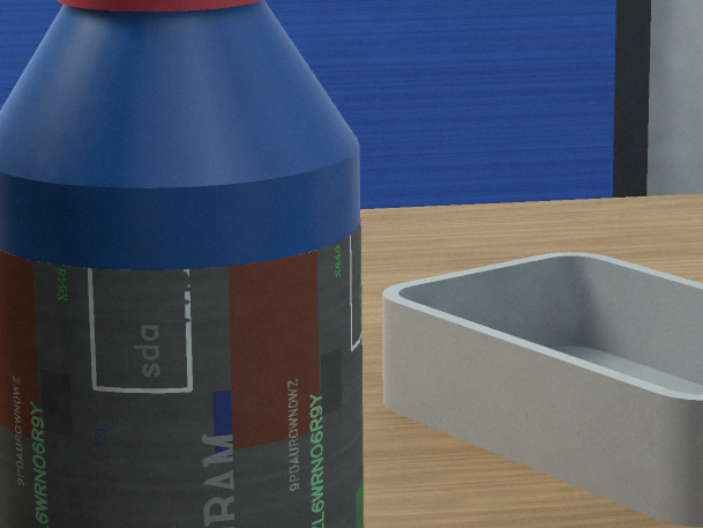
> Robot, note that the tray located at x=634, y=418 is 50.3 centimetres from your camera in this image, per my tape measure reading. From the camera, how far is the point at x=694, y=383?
58.5 centimetres
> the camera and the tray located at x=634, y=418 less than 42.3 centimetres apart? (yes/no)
no
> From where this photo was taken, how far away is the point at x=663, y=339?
59.3 centimetres
